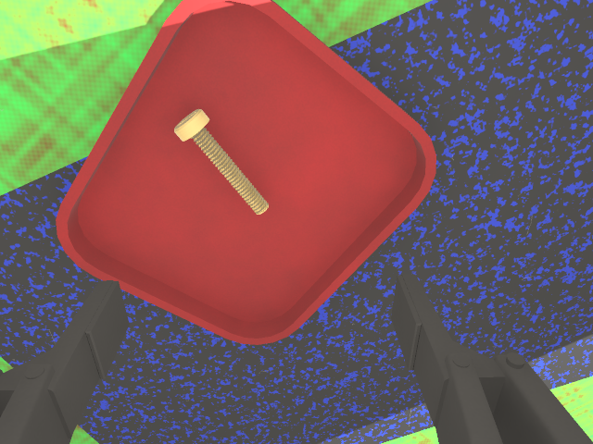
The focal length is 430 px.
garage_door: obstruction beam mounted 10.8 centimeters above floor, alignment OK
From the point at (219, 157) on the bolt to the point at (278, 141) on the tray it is 2.9 centimeters.
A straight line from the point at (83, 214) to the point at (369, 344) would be 18.3 centimeters long.
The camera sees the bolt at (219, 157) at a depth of 19 centimeters.
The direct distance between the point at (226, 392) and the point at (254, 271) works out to 10.3 centimeters.
